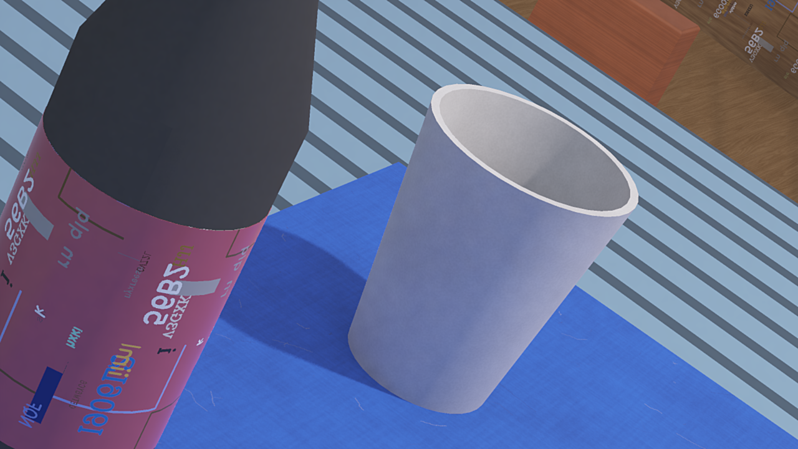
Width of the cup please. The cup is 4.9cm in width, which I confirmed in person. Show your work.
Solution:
Actual size ≈ 4.9 cm, as given
There's nothing to calculate: the width is 4.9 cm.
